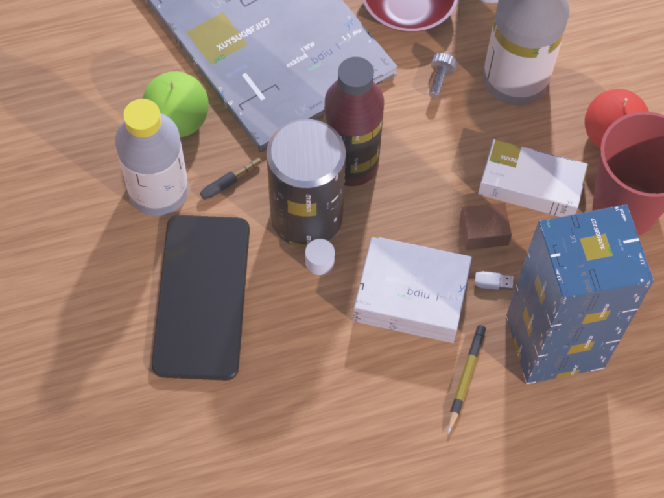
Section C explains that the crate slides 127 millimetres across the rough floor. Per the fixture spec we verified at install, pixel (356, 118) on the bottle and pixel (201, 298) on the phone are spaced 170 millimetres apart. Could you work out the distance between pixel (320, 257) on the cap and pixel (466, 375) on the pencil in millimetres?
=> 134 millimetres
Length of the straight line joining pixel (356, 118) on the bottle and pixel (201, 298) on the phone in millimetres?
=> 170 millimetres
